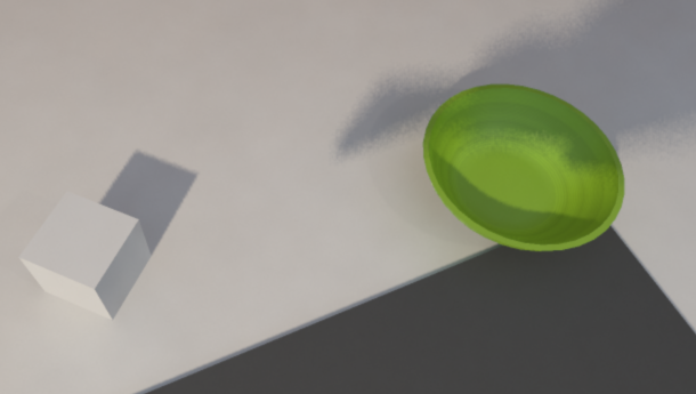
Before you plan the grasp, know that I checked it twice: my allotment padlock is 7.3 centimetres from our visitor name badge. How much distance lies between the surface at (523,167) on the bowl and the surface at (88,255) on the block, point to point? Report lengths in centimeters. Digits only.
22.4
